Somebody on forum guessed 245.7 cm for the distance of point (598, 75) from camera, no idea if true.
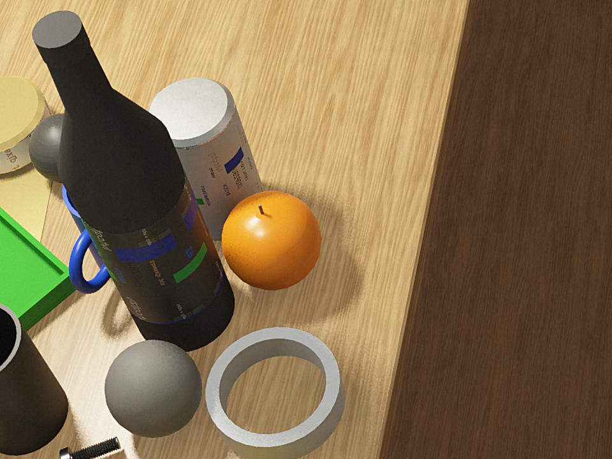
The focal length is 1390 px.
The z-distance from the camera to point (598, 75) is 211.1 cm.
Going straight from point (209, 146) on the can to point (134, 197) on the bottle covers 12.2 cm.
